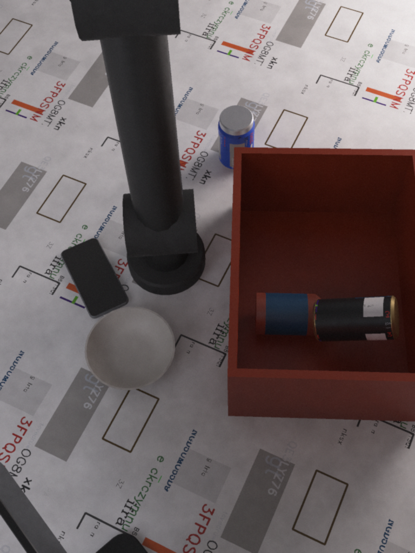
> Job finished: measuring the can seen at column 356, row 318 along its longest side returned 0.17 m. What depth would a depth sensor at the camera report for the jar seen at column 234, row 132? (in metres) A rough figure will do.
1.74
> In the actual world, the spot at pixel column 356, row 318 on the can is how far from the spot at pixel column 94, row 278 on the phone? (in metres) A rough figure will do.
0.61
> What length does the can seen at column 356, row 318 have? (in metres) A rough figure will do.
0.17
